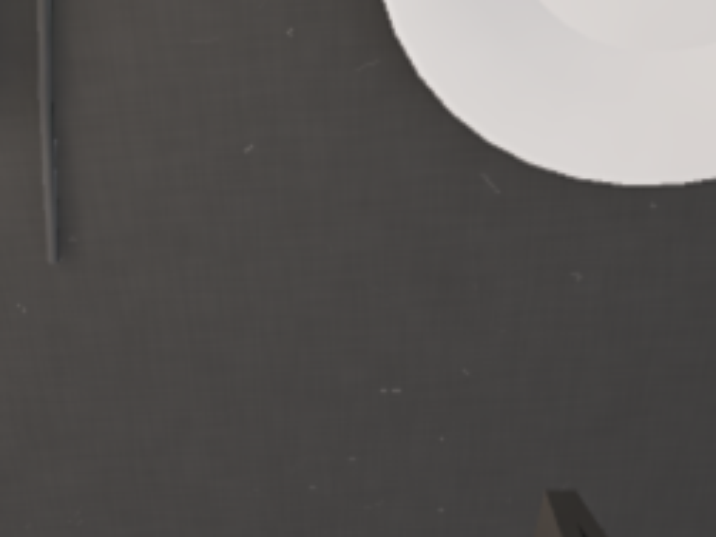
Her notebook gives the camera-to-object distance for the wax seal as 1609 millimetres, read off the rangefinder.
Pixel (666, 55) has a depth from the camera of 359 millimetres.
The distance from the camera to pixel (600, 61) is 356 millimetres.
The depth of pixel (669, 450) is 480 millimetres.
